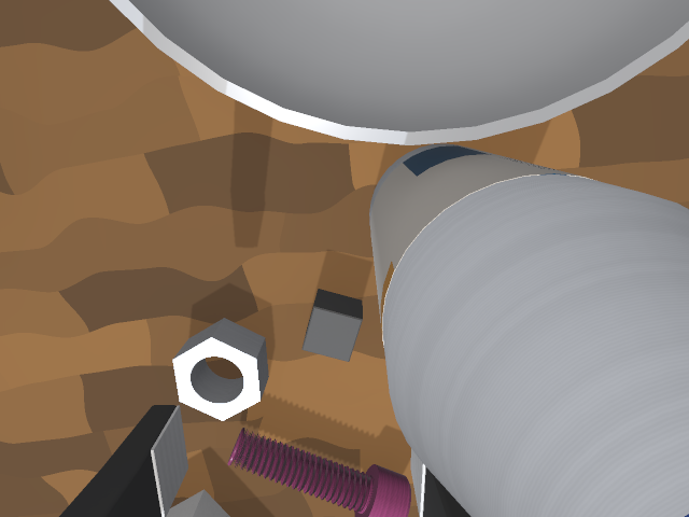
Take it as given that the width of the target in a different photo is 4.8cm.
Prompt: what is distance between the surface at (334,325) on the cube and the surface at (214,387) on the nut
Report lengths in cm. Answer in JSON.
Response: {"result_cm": 6.1}

